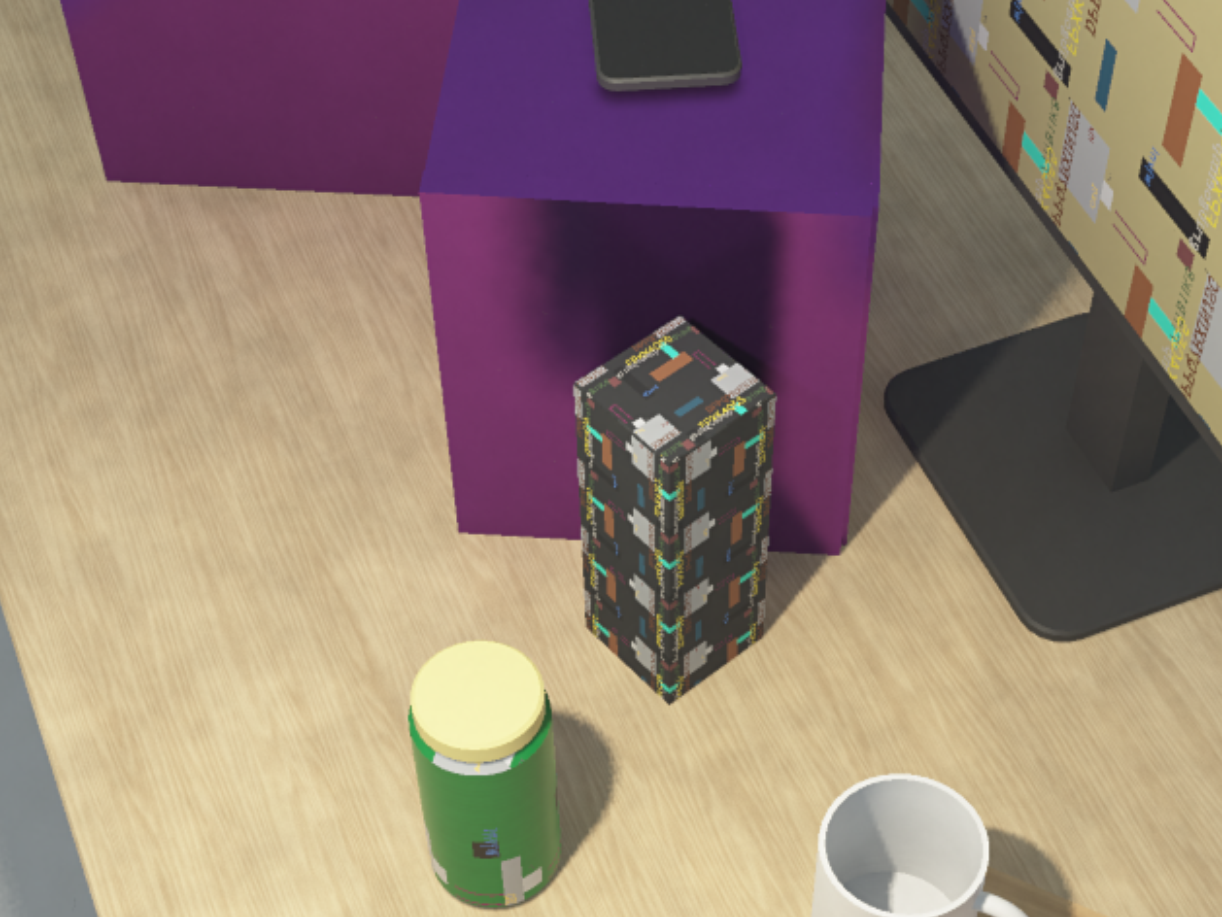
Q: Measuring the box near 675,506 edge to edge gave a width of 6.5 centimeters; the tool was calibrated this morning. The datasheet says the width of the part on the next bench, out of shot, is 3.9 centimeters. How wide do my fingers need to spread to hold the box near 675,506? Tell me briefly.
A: The physical width of the box near 675,506 comes out to 6.5 centimeters.
